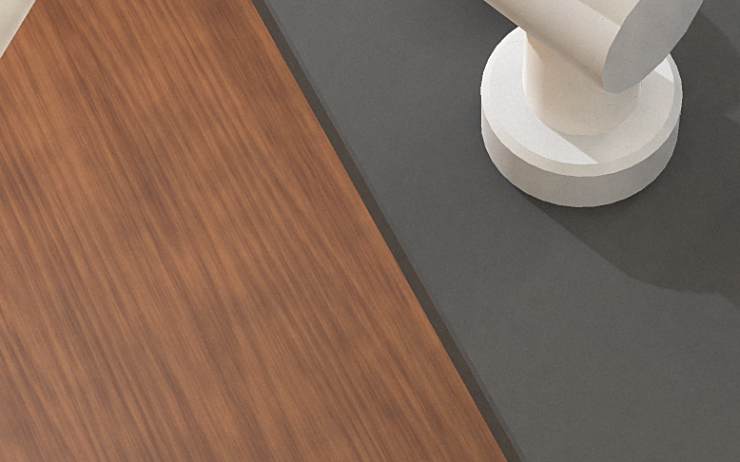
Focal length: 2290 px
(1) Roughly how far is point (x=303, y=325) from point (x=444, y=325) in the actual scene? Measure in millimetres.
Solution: 886 millimeters.
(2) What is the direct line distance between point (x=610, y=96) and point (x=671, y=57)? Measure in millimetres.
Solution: 62 millimeters.
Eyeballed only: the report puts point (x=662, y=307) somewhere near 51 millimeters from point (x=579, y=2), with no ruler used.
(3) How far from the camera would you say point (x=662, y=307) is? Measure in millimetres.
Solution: 1034 millimeters.
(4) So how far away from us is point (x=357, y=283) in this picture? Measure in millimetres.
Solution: 1937 millimeters.
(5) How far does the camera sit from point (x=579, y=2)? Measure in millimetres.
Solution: 945 millimeters.
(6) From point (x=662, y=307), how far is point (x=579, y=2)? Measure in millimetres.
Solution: 163 millimeters.
